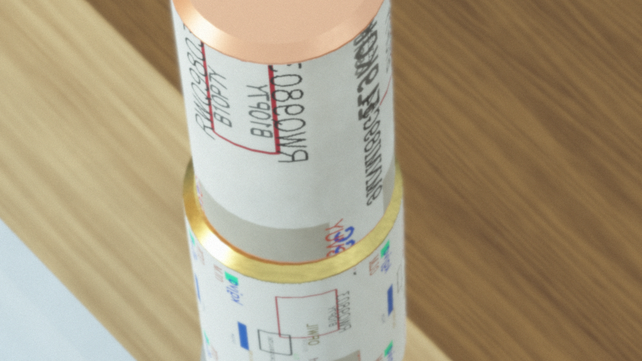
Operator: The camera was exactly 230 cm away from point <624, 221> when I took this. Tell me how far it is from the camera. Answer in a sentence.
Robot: Seen from the camera, point <624, 221> lies at a depth of 230 cm.
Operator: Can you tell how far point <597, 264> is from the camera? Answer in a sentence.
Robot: The depth of point <597, 264> is 227.9 cm.
